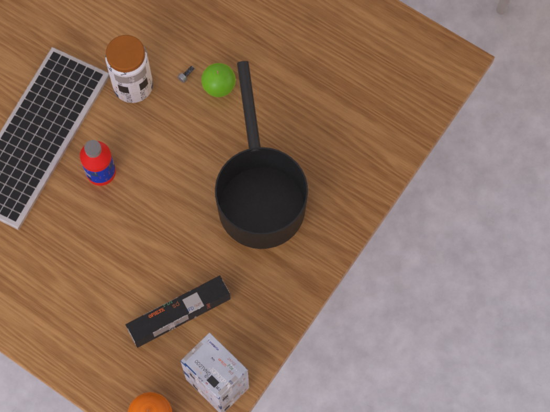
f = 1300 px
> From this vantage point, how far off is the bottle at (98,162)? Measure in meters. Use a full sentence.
The distance from the camera to the bottle at (98,162) is 2.37 m.
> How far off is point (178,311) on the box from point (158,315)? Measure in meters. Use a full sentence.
As the crow flies, point (178,311) on the box to point (158,315) is 0.04 m.
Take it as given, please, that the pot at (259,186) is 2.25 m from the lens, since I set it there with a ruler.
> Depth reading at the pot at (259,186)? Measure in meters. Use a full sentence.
The depth of the pot at (259,186) is 2.25 m.
